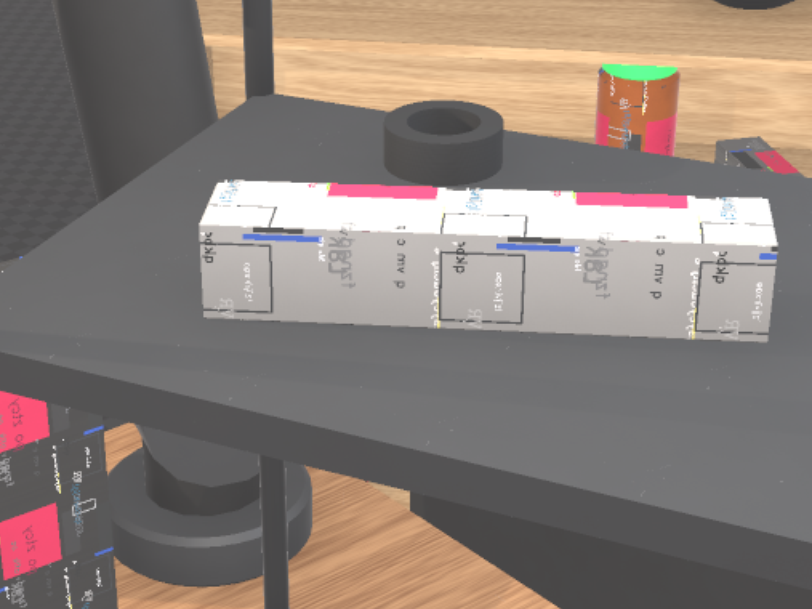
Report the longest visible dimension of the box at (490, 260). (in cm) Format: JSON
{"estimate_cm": 20.1}
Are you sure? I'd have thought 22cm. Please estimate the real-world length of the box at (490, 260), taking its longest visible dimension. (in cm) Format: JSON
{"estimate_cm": 20.1}
